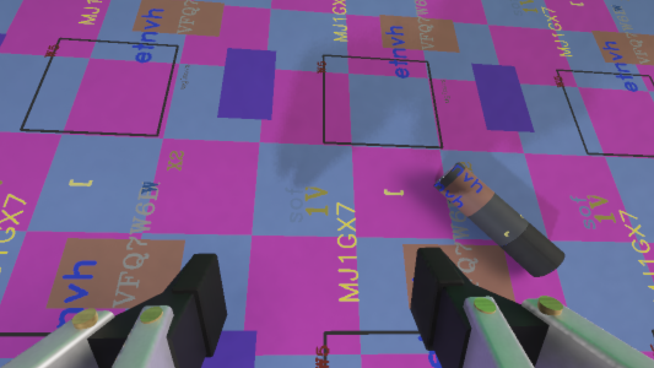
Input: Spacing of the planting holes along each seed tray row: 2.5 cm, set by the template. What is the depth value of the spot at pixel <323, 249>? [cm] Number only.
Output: 15.1
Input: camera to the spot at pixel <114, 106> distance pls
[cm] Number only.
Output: 16.6
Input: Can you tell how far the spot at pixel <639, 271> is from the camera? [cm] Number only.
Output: 16.6
